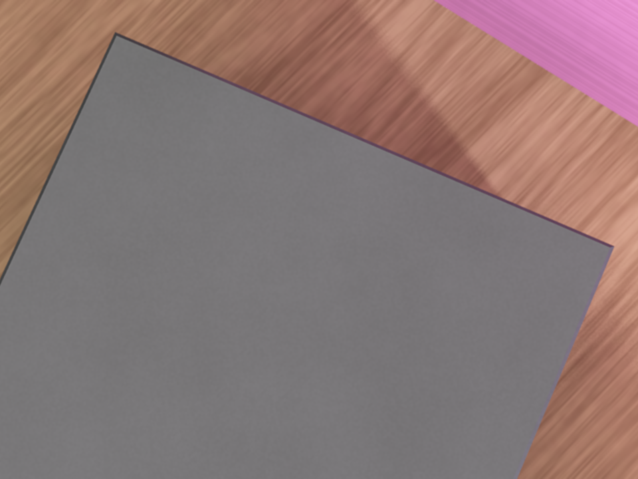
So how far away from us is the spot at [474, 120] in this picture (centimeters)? 49.8
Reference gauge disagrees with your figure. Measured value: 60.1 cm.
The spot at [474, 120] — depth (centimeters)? 60.1
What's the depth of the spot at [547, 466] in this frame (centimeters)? 58.5
